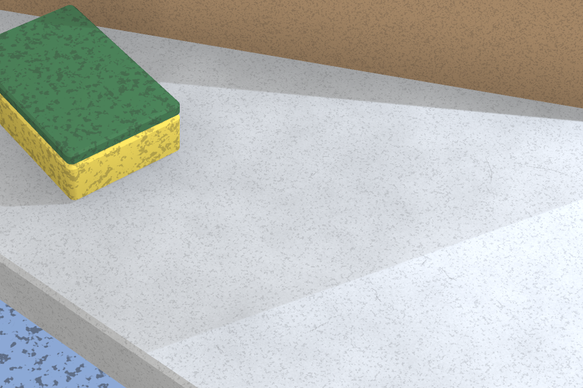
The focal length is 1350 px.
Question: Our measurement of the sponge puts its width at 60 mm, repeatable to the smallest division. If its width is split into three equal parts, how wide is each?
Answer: 20 mm

